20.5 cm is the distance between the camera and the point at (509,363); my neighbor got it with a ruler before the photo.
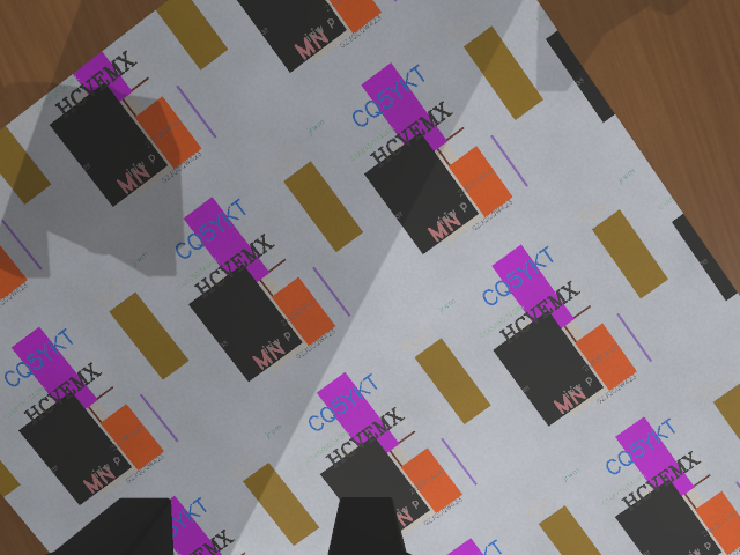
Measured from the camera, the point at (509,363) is 20.5 cm away.
